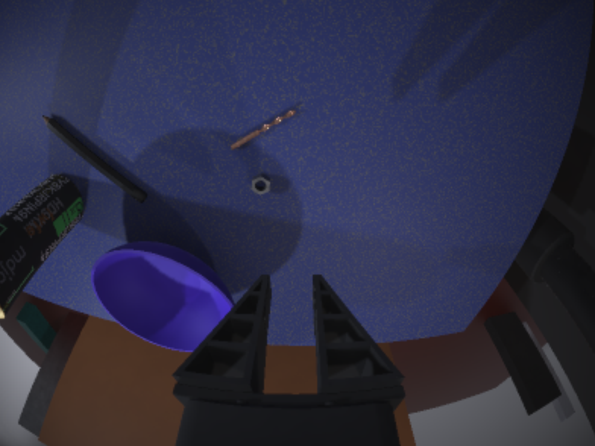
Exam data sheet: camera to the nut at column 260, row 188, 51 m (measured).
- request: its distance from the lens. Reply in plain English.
It looks closer to 0.198 m, so I'd double-check that 51 m.

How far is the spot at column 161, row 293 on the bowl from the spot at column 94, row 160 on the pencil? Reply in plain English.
Roughly 0.154 m in a straight line.

